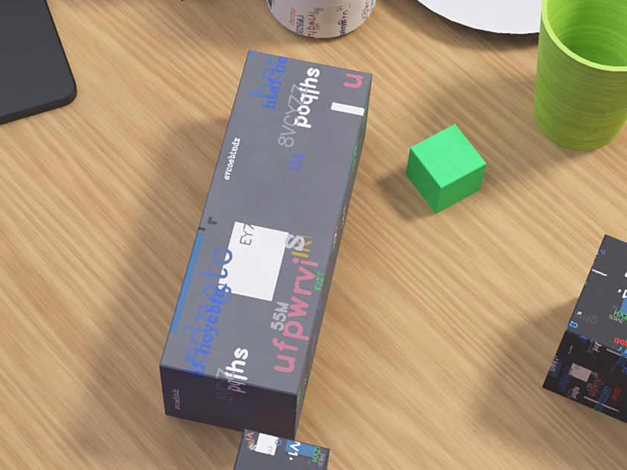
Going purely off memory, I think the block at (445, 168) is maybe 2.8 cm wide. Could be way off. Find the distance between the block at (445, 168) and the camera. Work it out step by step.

Actual size ~ 4.4 cm
Opposite edges: (414, 185), (476, 151)
Apparent size = sqrt((476 - 414)**2 + (185 - 151)**2) = 71 px
Focal length ~ 1590 px
Distance = focal length * actual size / apparent size = 1590 * 4.4 / 71 = 98.5 cm
